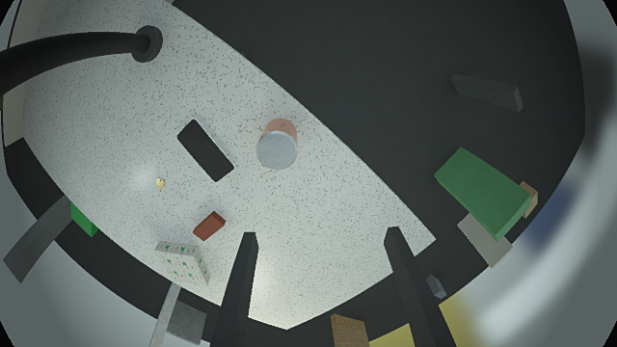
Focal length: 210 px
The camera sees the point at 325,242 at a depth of 0.619 m.
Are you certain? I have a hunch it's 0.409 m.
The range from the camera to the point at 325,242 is 0.619 m.
